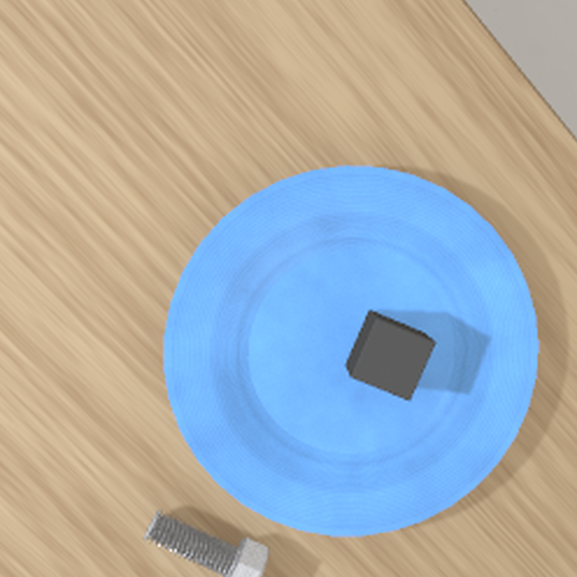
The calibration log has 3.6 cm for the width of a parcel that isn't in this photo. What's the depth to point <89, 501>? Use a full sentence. The range from the camera to point <89, 501> is 37 cm.
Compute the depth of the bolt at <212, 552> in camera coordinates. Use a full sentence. In camera coordinates, the bolt at <212, 552> has a depth of 35.6 cm.
